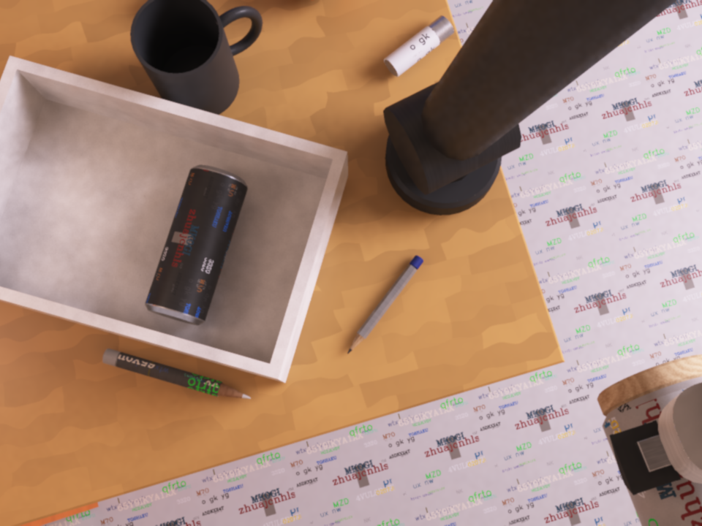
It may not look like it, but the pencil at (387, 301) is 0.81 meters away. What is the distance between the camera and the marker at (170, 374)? 0.796 meters
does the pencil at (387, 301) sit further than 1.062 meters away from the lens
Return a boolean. false
